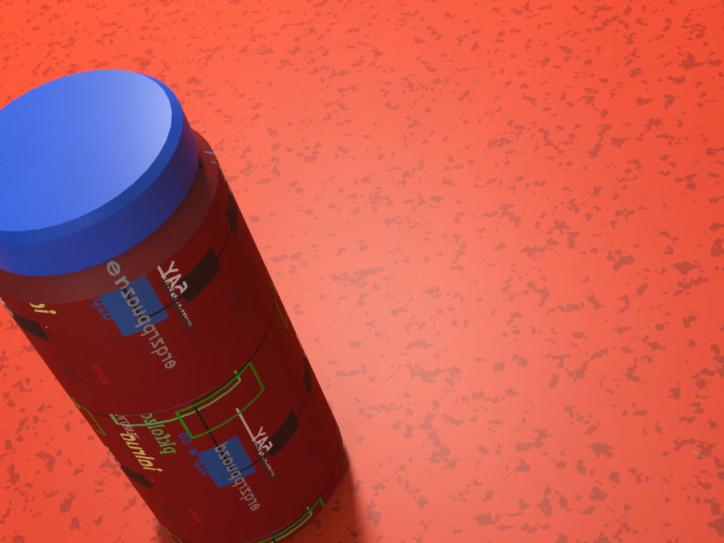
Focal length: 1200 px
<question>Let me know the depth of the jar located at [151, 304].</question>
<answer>28.2 cm</answer>
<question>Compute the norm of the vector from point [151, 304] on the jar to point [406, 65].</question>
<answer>25.7 cm</answer>
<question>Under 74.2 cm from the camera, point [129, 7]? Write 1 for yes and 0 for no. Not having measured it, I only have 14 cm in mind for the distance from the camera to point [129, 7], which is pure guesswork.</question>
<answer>1</answer>
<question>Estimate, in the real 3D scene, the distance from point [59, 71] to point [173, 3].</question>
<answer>6.5 cm</answer>
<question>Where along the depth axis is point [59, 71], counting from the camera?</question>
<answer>57.3 cm</answer>
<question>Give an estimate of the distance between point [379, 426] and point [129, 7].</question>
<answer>30 cm</answer>
